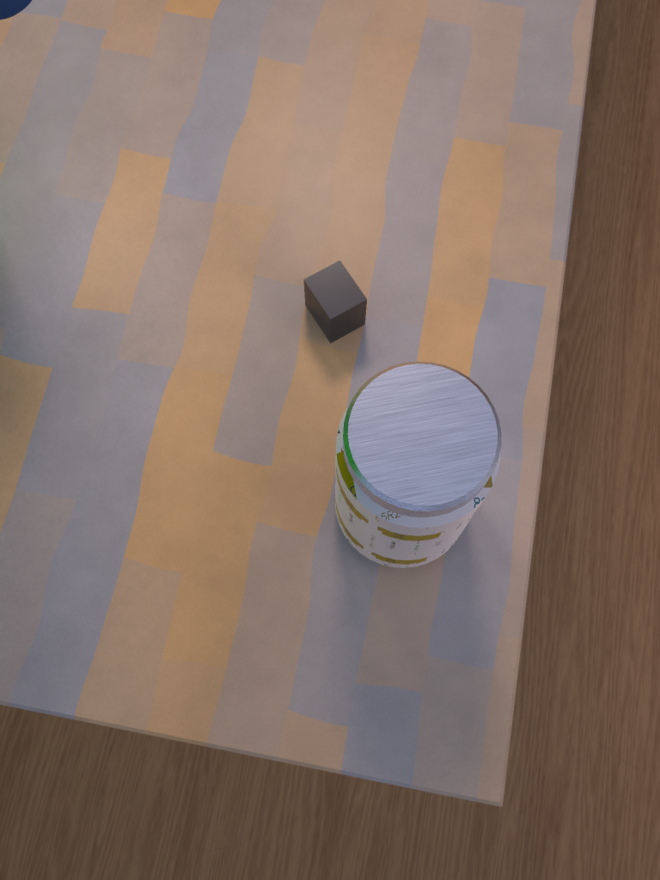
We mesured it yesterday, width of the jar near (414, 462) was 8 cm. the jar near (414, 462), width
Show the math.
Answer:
Actual size = 8.0 cm (your figure)
There's nothing to calculate: the width is 8.0 cm.
